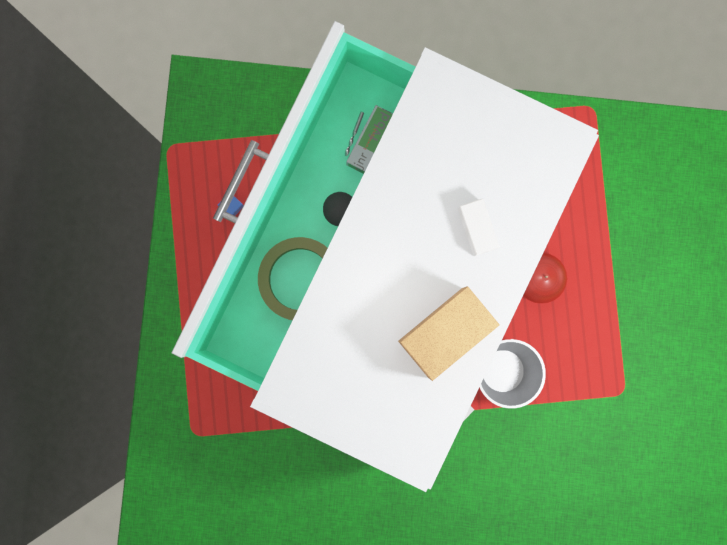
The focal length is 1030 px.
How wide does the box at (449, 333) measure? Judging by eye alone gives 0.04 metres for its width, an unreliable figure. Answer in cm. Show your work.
Distance ≈ 110.1 cm
Edge pixels: (432, 312), (465, 353)
Apparent size = √((465 − 432)² + (353 − 312)²) = 53 px
Actual size = distance × apparent size ÷ focal length = 110.1 × 53 ÷ 1030 = 5.7 cm
